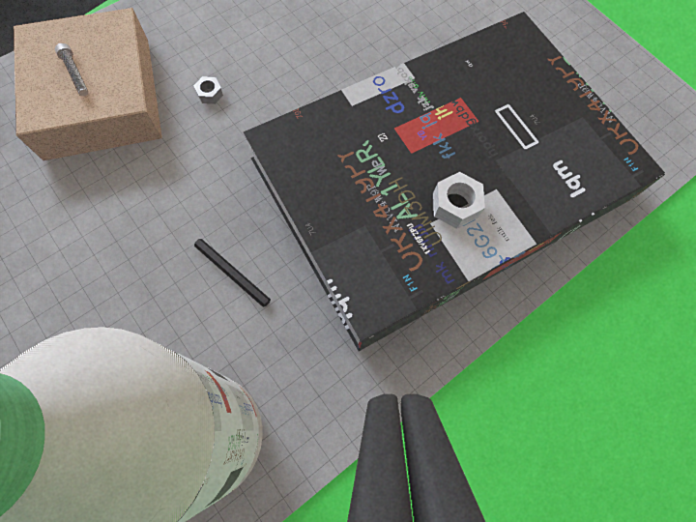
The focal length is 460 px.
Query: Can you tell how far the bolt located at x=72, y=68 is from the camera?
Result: roughly 28.9 centimetres
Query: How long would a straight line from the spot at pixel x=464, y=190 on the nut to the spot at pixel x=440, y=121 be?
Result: roughly 5.4 centimetres
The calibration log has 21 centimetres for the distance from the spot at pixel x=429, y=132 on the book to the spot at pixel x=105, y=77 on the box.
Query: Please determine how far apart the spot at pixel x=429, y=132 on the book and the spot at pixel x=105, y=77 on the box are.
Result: 21 centimetres
